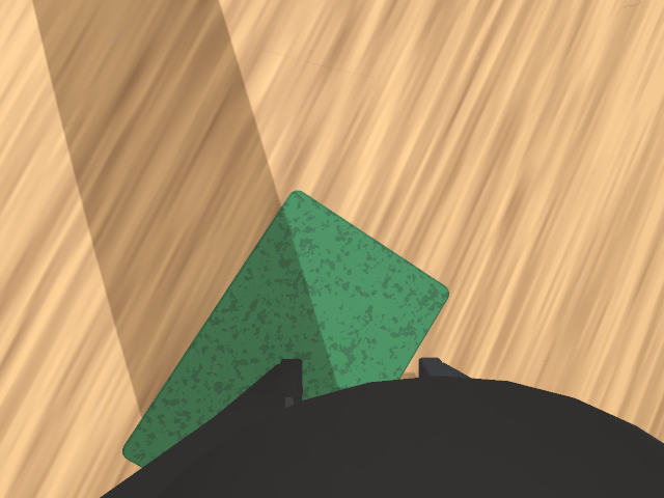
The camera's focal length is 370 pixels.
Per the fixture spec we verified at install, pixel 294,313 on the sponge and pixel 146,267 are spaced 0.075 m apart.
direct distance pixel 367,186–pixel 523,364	0.118 m
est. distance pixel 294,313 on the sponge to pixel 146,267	0.075 m
